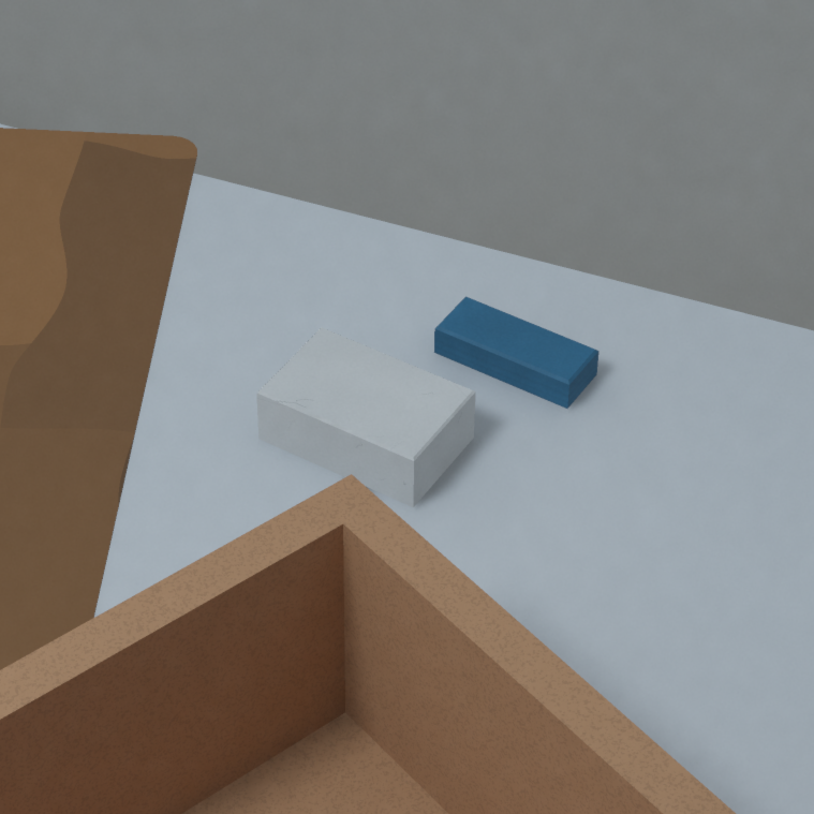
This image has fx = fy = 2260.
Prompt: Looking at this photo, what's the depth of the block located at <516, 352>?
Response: 69.6cm

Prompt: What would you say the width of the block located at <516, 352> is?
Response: 2cm

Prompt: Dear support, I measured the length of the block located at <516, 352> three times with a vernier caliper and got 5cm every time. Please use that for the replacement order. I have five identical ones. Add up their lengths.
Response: 25cm

